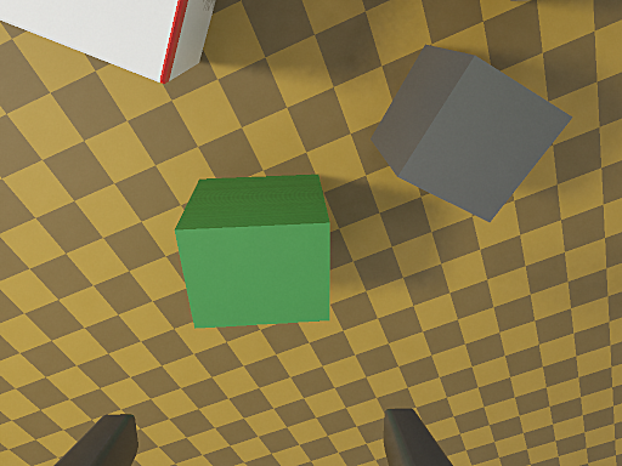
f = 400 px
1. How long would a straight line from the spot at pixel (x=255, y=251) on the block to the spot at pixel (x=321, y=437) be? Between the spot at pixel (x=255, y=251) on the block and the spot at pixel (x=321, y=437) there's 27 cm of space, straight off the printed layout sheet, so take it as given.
27 cm
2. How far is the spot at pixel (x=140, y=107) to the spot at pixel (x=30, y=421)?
30.8 cm
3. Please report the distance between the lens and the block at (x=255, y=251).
20.8 cm
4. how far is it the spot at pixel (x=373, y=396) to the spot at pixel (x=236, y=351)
13.6 cm
